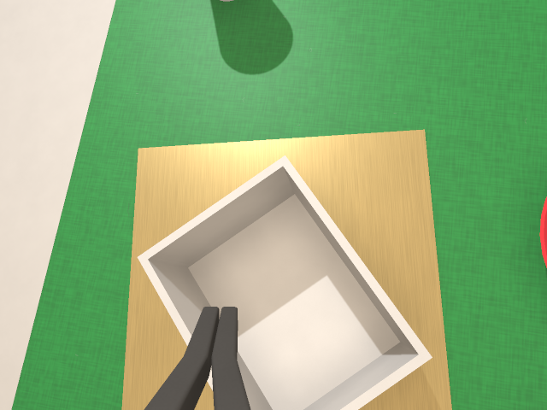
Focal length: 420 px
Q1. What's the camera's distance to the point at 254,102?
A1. ~43.2 centimeters

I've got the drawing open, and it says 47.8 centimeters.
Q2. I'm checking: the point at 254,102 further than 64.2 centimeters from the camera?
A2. no

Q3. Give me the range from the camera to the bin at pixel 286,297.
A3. ~42 centimeters

